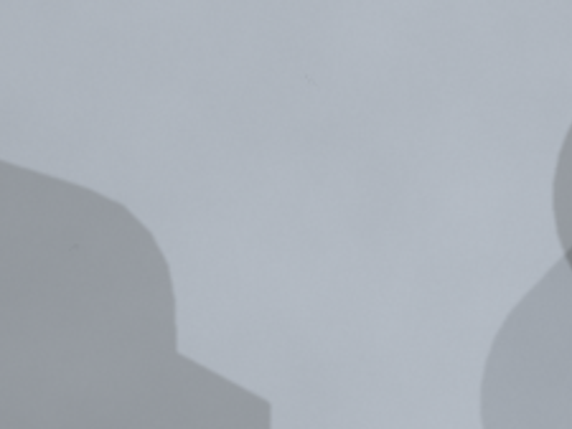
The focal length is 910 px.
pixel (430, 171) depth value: 18 cm
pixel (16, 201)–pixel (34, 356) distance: 3 cm
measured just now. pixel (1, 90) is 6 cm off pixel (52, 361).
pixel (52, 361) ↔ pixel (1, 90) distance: 6 cm
